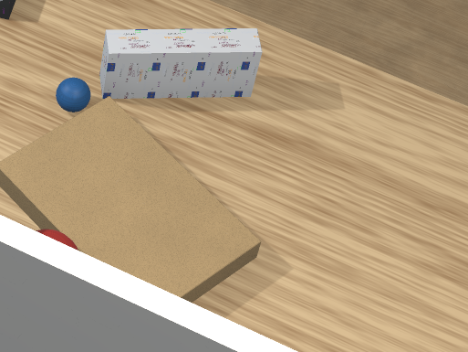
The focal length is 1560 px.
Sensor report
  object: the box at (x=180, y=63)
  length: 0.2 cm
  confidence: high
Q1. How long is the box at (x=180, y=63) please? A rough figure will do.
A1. That 0.2 cm doesn't fit this picture. I'd estimate 0.2 m.

